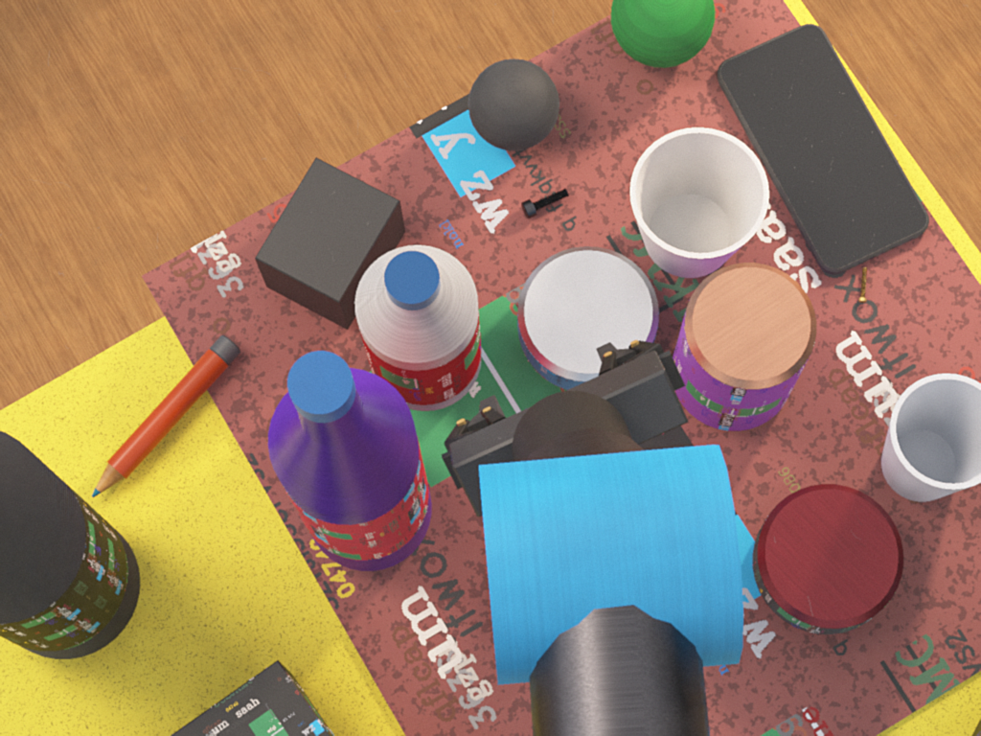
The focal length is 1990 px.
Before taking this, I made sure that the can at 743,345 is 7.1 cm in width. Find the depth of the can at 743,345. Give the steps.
True size ≈ 7.1 cm (given)
Edges: (682, 325), (802, 368)
Size in the image = sqrt((802 - 682)^2 + (368 - 325)^2) = 127 px
Depth = focal length * true size / size in the image = 1990 * 7.1 / 127 = 111.3 cm
